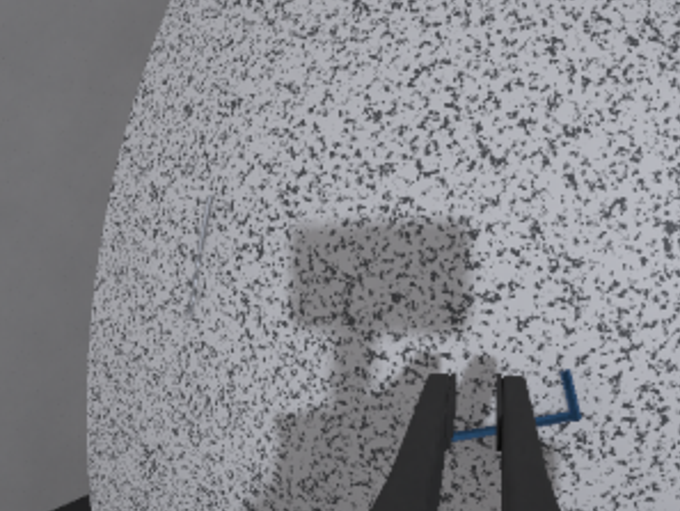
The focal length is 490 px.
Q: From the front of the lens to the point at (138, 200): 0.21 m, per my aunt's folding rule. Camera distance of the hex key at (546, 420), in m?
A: 0.124
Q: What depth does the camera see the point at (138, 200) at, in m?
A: 0.21
